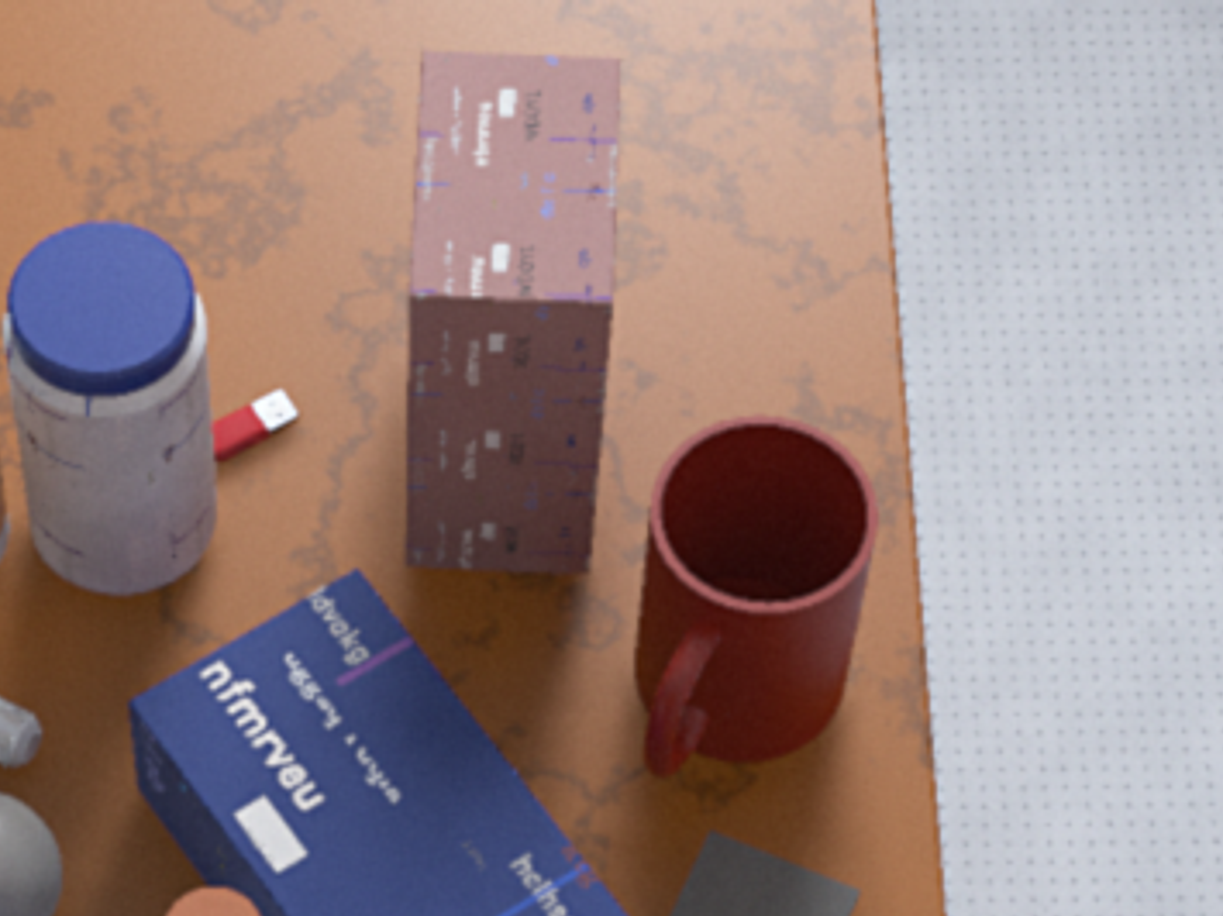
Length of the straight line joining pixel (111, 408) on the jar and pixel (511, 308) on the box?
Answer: 0.14 m.
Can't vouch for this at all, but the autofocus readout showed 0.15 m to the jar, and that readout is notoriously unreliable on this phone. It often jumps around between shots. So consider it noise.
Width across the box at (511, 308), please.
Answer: 0.06 m.
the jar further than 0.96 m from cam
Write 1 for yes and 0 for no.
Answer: 1
